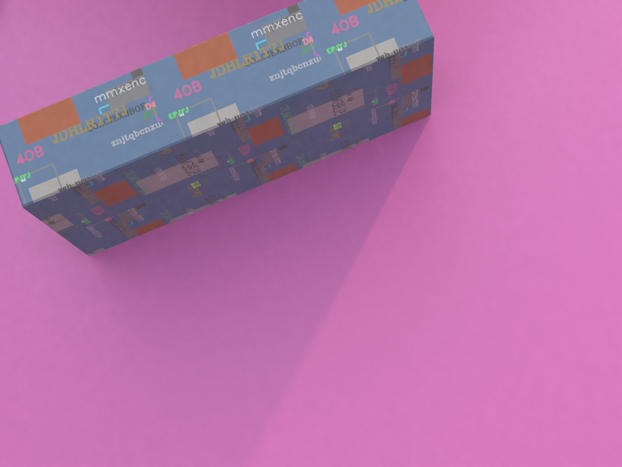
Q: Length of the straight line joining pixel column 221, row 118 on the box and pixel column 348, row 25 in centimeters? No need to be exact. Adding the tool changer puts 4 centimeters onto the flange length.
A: approx 6 centimeters
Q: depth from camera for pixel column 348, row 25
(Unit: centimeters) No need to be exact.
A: It's 46 centimeters away.
